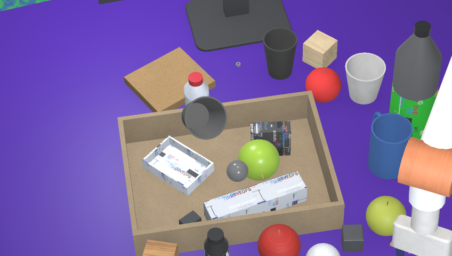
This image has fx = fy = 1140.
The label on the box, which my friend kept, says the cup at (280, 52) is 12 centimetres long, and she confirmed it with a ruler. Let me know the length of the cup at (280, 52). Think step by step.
True size ≈ 12.0 cm, as given
Answer: 12.0 cm
